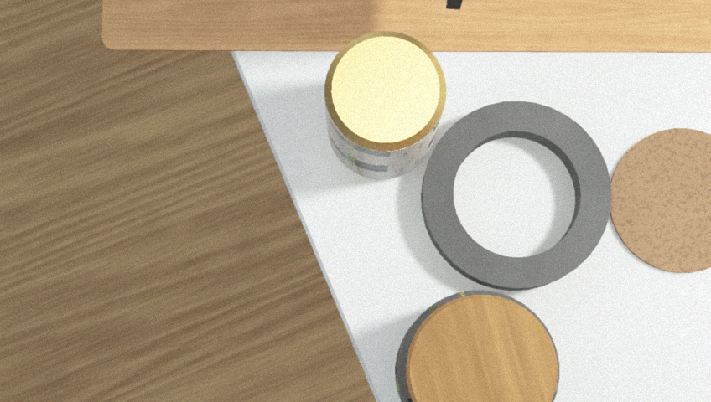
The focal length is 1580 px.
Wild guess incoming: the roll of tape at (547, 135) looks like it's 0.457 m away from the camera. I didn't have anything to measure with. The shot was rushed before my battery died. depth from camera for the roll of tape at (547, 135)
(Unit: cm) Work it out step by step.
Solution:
Real span: about 11.4 cm
Endpoints: (448, 262), (583, 128)
Span in pixels = sqrt((583 - 448)^2 + (262 - 128)^2) = 190 px
Depth = focal length * real span / span in pixels = 1580 * 11.4 / 190 = 94.8 cm
